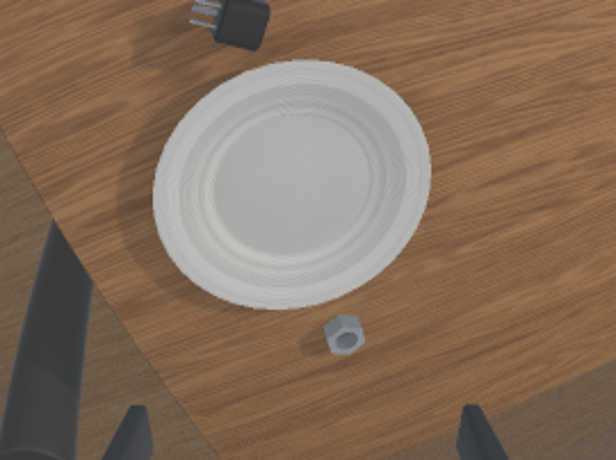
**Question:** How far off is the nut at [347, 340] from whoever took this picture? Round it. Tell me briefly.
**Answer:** The depth is 50 centimetres.

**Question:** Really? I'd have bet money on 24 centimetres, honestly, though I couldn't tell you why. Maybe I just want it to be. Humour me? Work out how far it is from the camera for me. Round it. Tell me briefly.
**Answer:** Somewhere near 50 centimetres.

